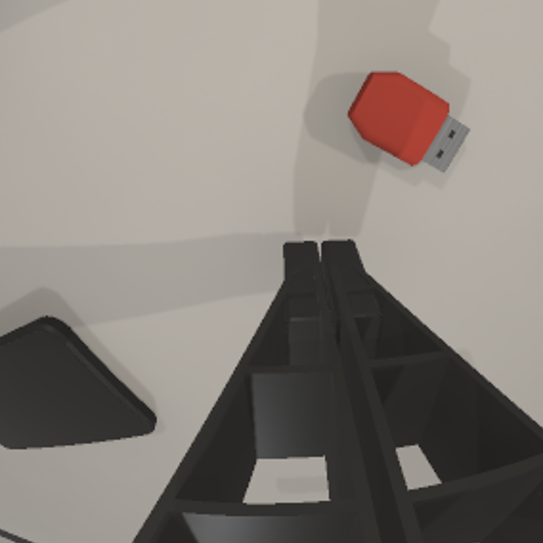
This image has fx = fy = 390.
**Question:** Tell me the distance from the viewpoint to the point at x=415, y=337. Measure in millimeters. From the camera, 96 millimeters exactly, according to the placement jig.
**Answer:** The camera is 96 millimeters from the point at x=415, y=337.

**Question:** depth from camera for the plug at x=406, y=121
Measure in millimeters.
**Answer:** The camera is 118 millimeters from the plug at x=406, y=121.

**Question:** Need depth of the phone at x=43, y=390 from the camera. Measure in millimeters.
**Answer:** 216 millimeters.

